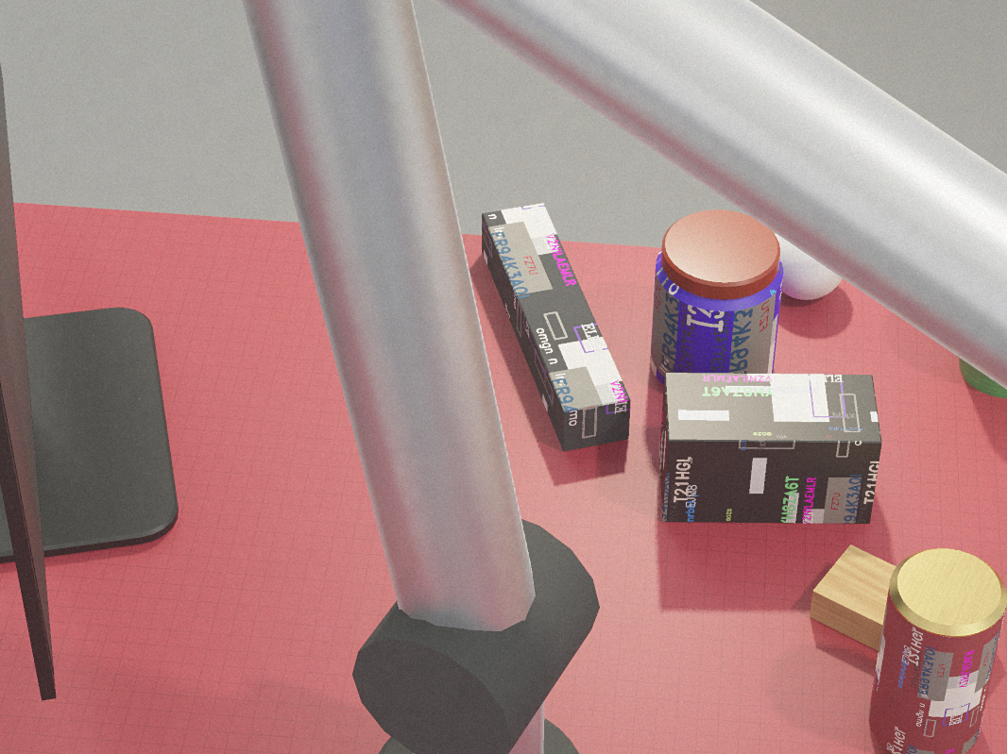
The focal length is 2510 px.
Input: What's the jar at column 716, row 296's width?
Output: 0.08 m
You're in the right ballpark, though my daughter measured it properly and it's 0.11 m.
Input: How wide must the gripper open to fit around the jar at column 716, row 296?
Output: 0.11 m
